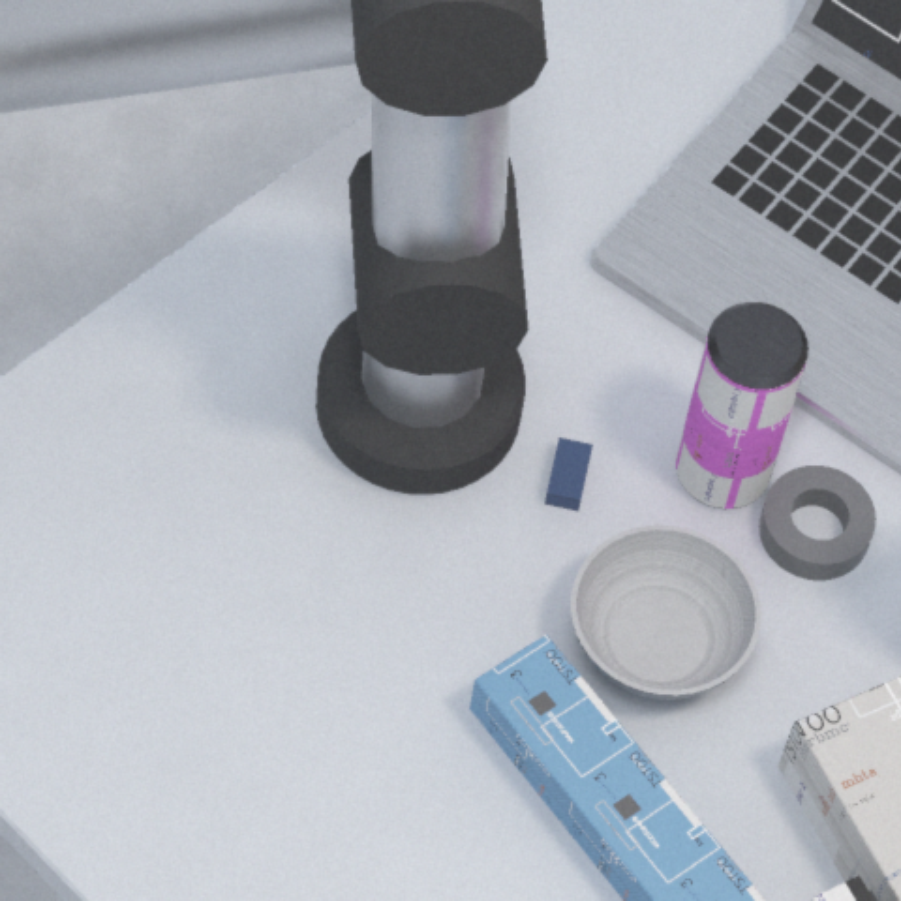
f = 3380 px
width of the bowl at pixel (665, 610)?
0.1 m.

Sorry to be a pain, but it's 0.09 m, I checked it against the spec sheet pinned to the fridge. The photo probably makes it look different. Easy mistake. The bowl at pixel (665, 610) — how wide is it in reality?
0.09 m.

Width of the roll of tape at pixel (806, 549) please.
0.05 m.

